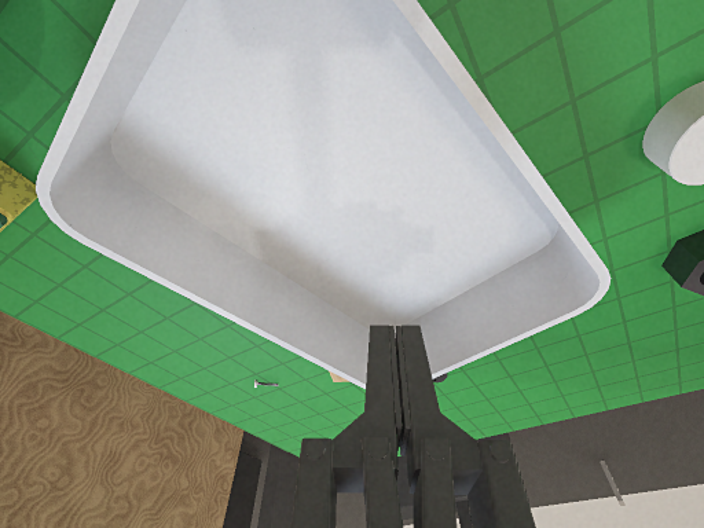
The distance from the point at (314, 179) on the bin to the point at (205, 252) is 0.076 m.
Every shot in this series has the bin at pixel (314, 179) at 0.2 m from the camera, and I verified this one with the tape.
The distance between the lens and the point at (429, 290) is 0.261 m.
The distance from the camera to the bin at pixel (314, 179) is 0.2 m.
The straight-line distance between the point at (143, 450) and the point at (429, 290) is 0.536 m.
